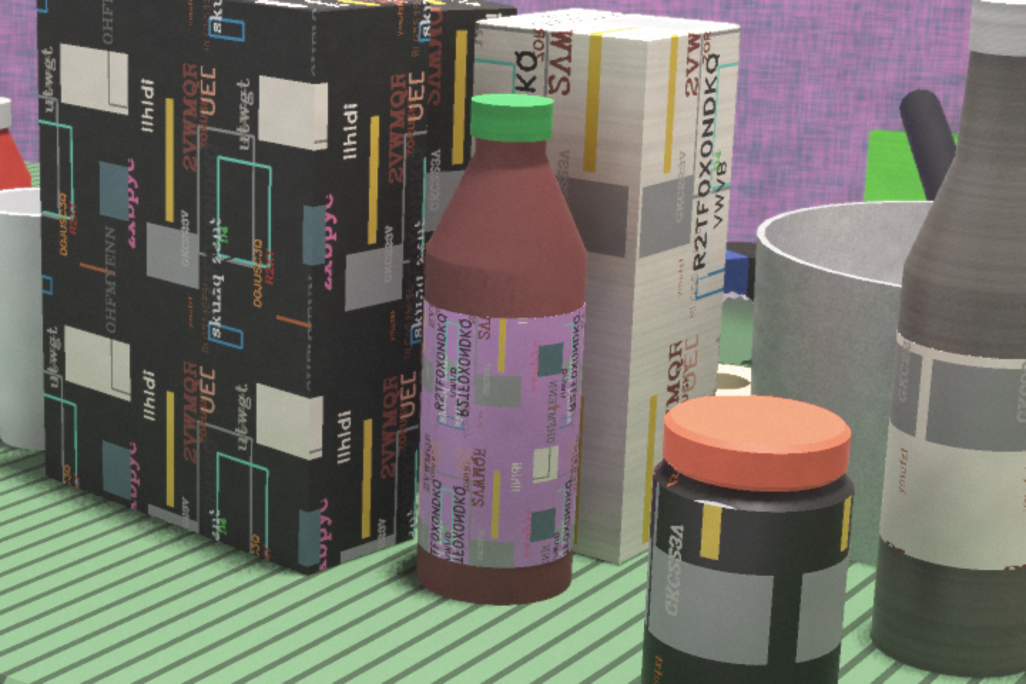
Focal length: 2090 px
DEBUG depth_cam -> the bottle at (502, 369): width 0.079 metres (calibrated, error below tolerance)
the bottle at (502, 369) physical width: 0.079 metres
